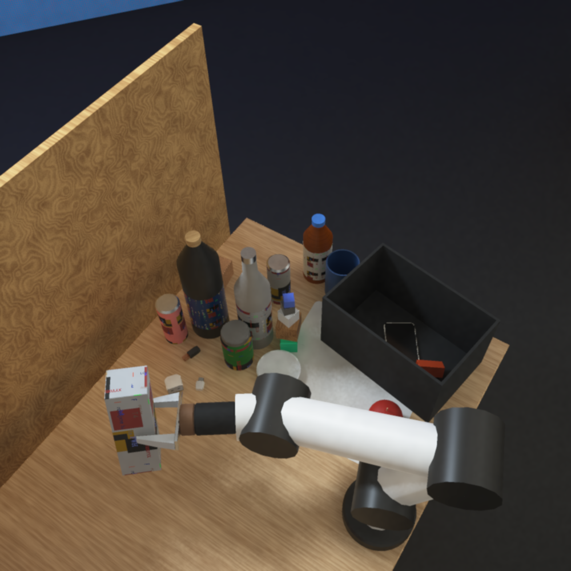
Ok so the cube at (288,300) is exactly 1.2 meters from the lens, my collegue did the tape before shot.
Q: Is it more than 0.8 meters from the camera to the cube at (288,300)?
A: yes
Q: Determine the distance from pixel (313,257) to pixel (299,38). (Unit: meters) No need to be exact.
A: ~2 meters
